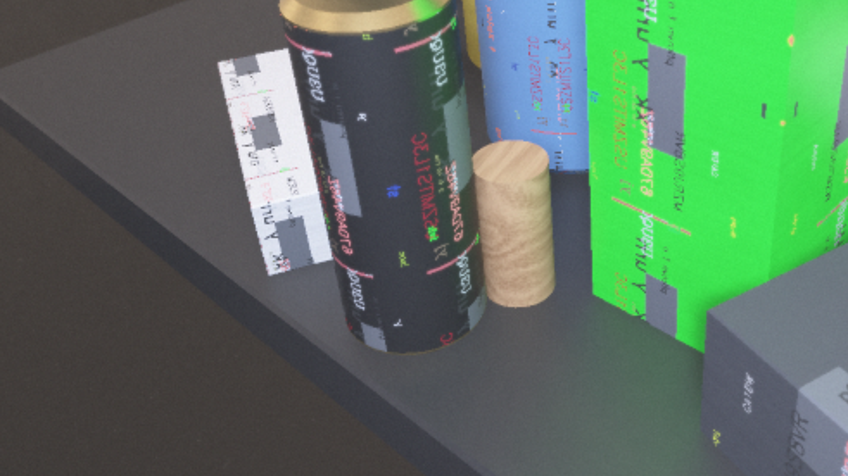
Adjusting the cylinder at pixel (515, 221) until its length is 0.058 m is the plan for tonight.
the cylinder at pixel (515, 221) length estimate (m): 0.063
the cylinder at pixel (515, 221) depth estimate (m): 0.359
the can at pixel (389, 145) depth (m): 0.308
